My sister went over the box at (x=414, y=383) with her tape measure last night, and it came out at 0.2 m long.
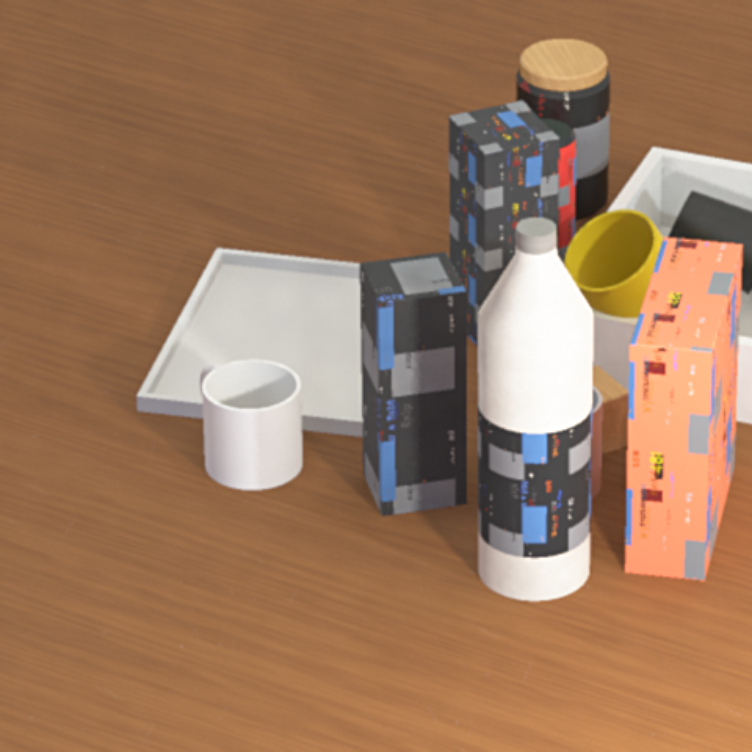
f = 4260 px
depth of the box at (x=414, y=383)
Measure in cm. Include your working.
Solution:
True size = 20.0 cm (as stated)
Edge pixels: (413, 256), (413, 511)
Size in pixels = 511 - 256 = 255 px
Depth = focal length * true size / size in pixels = 4260 * 20.0 / 255 = 334.1 cm
